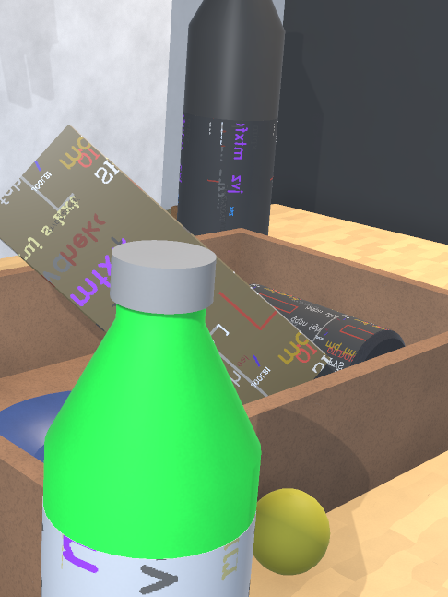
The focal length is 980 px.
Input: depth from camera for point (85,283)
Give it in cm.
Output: 52.2 cm
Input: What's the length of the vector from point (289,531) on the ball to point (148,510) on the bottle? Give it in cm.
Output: 19.9 cm
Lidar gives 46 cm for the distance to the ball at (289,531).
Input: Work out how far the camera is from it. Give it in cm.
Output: 46 cm
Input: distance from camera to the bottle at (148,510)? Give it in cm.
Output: 27.1 cm
